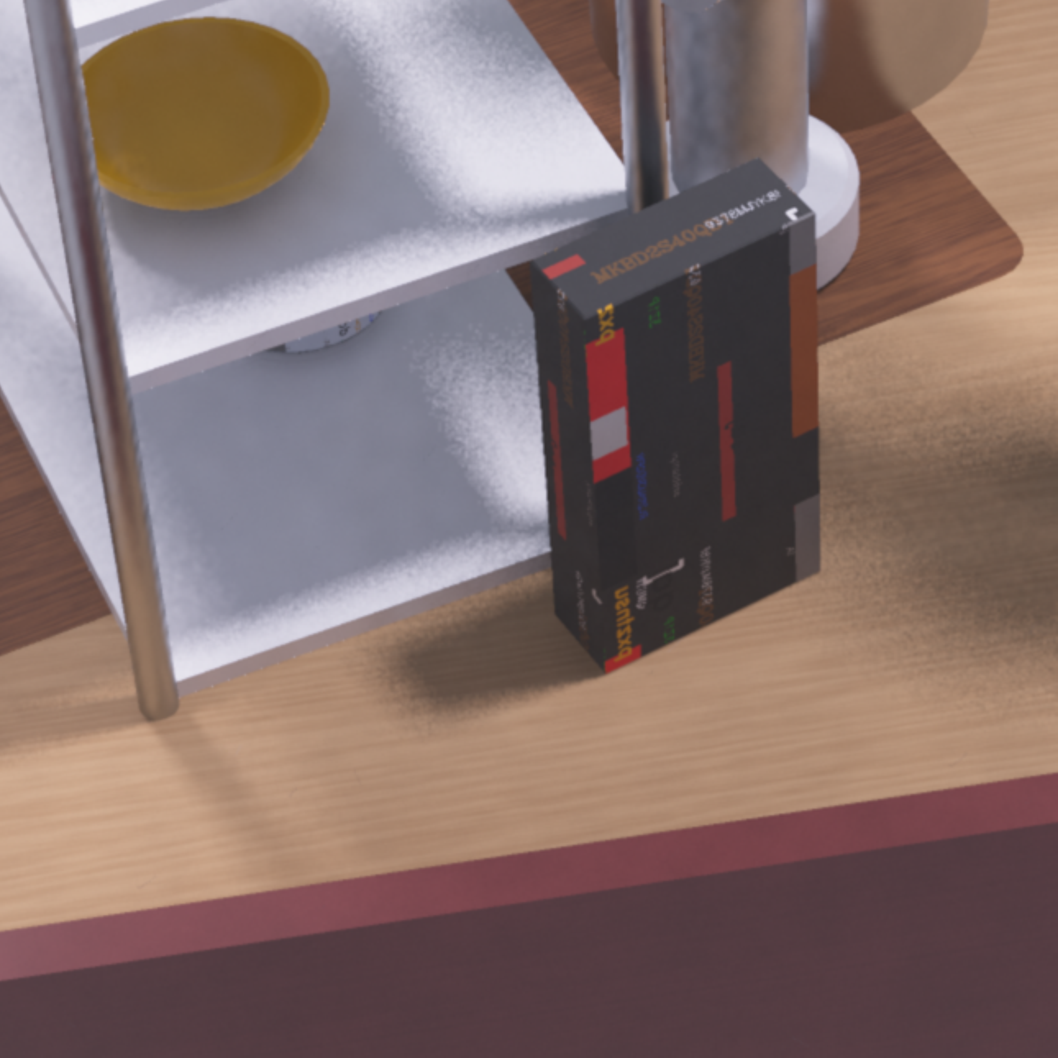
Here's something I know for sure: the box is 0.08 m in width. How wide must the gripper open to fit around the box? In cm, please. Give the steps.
Physical size = 8.0 cm (from the question)
Answer: 8.0 cm
